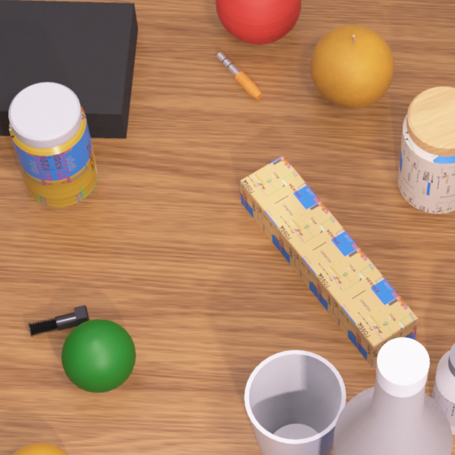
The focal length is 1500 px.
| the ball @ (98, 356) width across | 5.6 centimetres |
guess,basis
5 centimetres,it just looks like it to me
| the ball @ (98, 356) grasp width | 5.6 centimetres |
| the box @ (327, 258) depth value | 119.3 centimetres |
